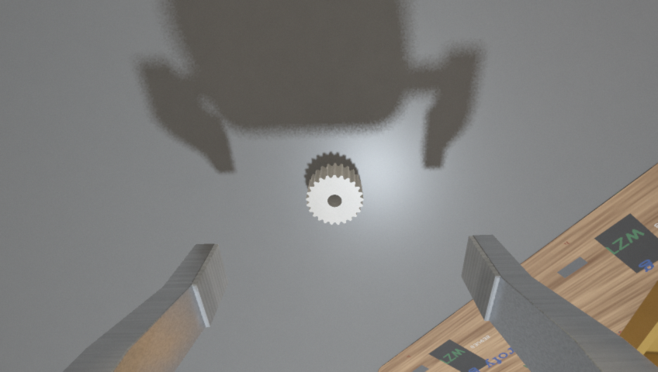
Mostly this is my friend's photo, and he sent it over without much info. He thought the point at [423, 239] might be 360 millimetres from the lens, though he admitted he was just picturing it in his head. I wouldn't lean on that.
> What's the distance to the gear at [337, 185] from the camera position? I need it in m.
0.172 m or so.
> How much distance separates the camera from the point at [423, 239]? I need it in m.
The camera is 0.208 m from the point at [423, 239].
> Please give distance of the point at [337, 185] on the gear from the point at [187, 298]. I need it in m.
Around 0.093 m, point to point.
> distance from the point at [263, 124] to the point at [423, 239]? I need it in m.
About 0.129 m, straight-line.
